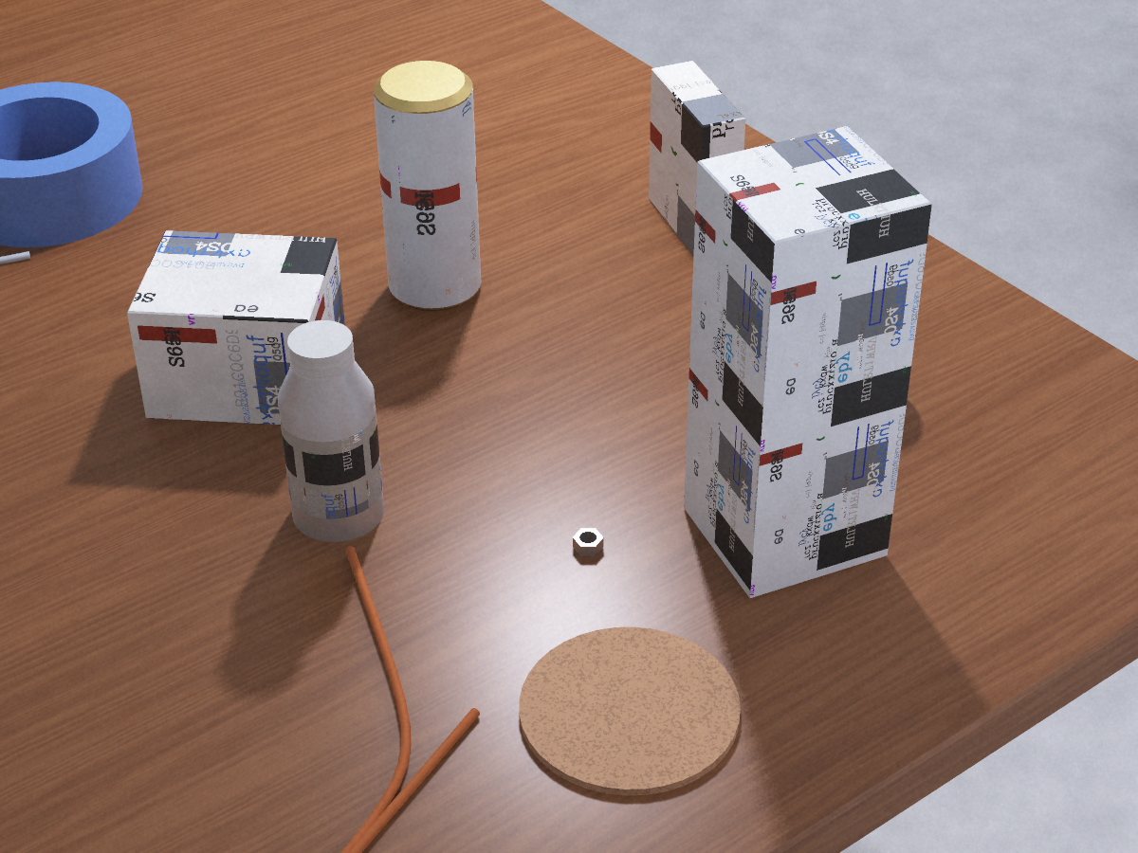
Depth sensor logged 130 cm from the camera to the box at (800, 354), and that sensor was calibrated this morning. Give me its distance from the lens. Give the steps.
Depth = 130.0 cm (as stated)
So the depth is 130.0 cm.
